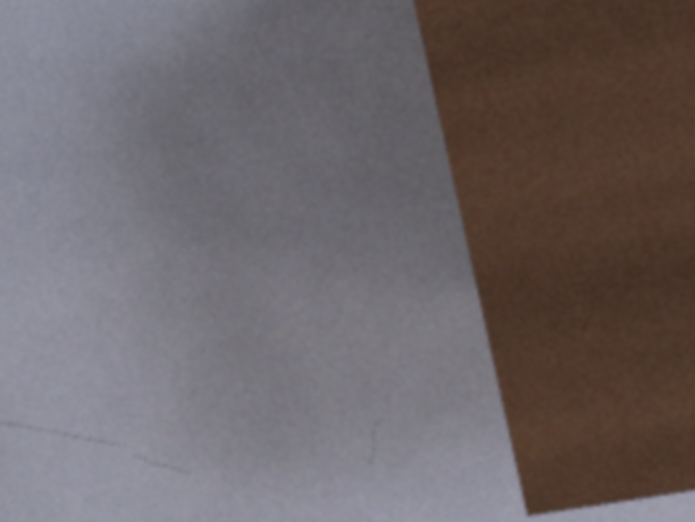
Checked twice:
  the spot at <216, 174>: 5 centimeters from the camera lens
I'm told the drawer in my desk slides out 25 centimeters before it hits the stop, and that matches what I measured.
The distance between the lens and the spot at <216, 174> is 5 centimeters.
